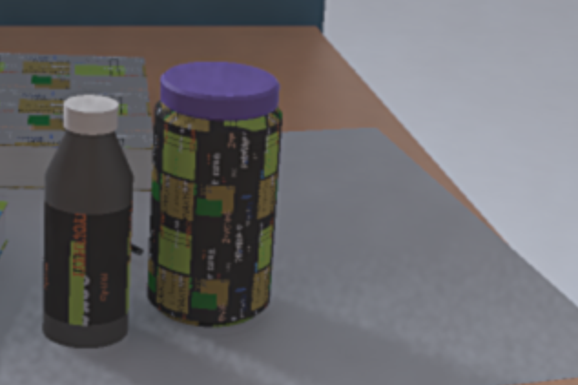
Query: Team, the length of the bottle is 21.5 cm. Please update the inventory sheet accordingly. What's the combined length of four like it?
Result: That comes to 86 cm.
